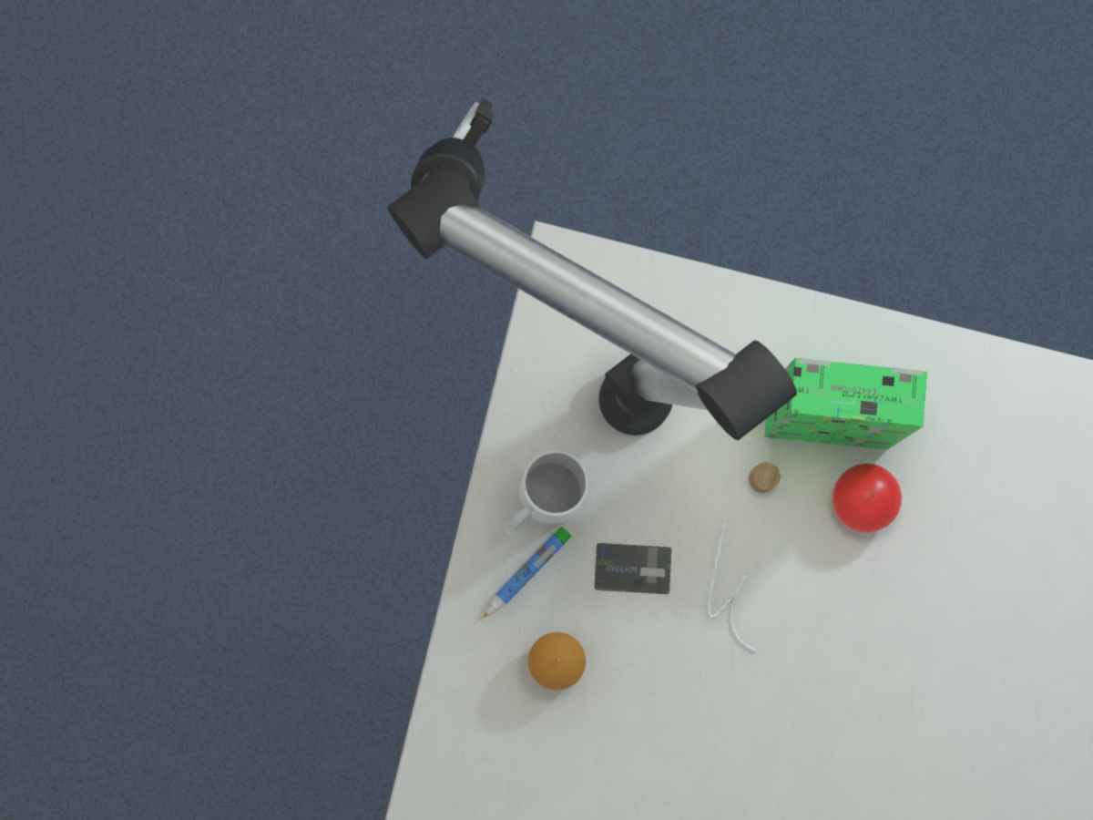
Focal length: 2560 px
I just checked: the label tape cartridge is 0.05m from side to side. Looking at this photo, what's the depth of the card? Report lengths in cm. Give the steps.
True size ~ 5.3 cm
Edges: (631, 591), (634, 545)
Apparent size = sqrt((634 - 631)**2 + (591 - 545)**2) = 46 px
Distance = focal length * true size / apparent size = 2560 * 5.3 / 46 = 295.0 cm
